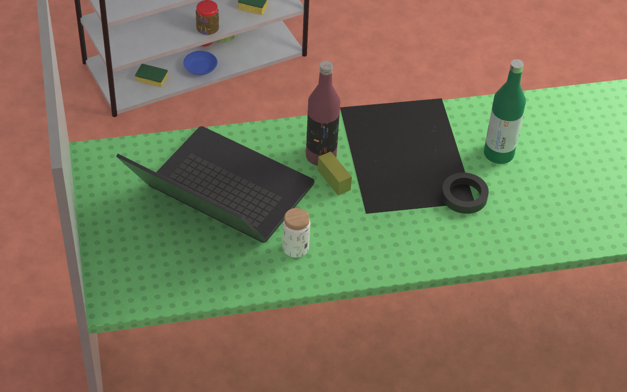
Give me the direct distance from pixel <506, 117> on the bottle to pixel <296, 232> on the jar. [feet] 2
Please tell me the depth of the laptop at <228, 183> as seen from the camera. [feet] 10
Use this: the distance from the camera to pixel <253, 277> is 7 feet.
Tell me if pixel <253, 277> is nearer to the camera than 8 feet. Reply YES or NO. YES
